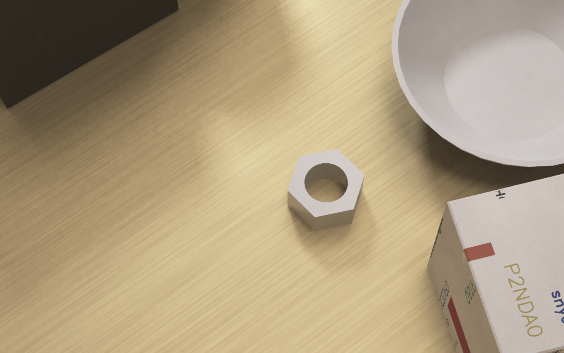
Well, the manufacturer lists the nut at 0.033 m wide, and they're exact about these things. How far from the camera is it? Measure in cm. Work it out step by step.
Real size ~ 3.3 cm (as stated)
Opposite edges: (291, 179), (358, 200)
Apparent size = sqrt((358 - 291)**2 + (200 - 179)**2) = 70 px
Focal length ~ 1170 px
Distance = focal length * real size / apparent size = 1170 * 3.3 / 70 = 55.2 cm
